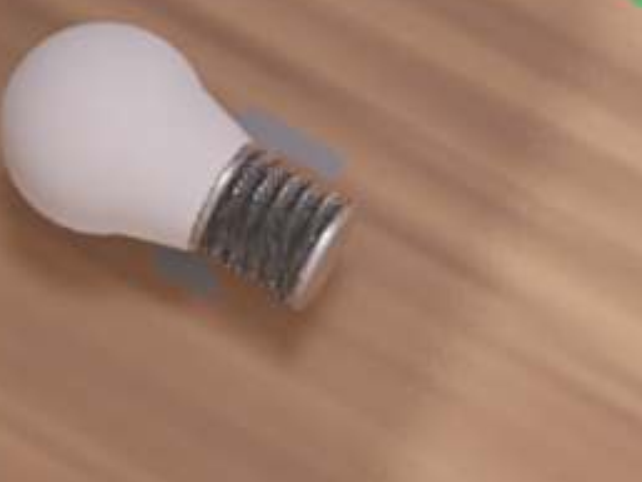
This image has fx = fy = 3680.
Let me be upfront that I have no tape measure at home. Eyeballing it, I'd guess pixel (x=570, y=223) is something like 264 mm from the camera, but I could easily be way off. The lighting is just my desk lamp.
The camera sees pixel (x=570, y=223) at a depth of 357 mm.
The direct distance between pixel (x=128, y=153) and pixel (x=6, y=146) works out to 13 mm.
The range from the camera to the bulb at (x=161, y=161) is 341 mm.
